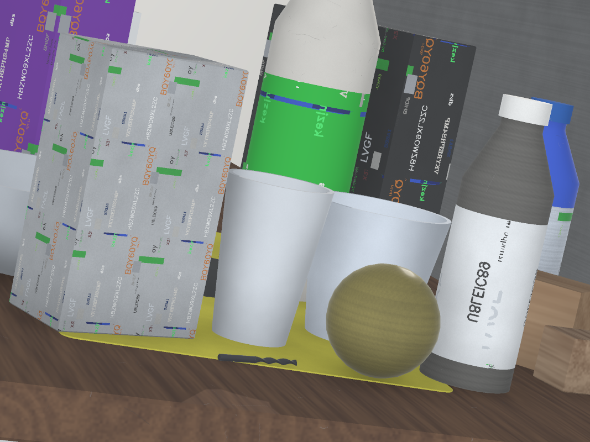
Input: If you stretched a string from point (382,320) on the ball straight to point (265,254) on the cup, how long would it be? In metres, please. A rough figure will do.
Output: 0.09
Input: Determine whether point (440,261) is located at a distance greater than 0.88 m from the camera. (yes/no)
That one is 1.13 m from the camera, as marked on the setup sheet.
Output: yes
